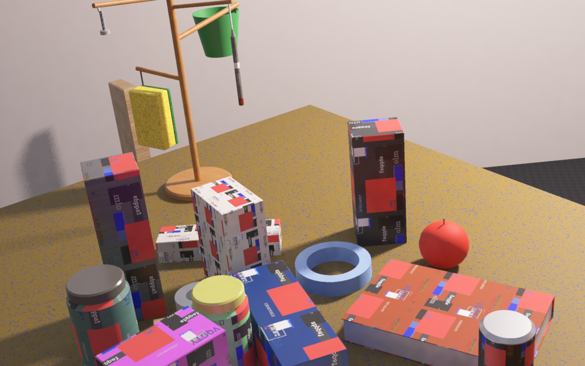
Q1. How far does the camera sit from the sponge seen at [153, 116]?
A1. 1313 millimetres

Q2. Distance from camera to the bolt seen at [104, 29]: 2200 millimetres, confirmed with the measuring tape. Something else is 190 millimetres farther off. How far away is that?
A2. 2390 millimetres

